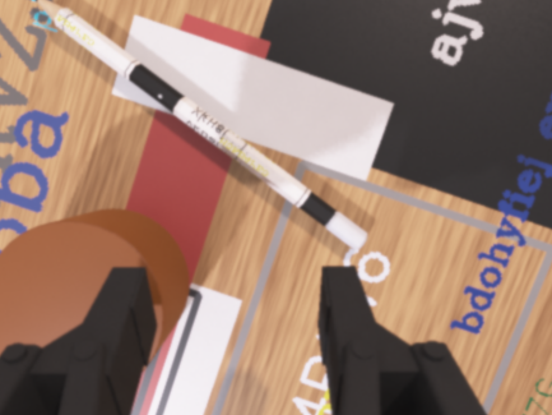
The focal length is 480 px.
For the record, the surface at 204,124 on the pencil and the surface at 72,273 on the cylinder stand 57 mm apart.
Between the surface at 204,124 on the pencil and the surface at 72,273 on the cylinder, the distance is 57 mm.
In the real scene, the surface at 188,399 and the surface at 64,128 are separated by 98 mm, point to point.
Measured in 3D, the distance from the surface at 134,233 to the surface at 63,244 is 18 mm.
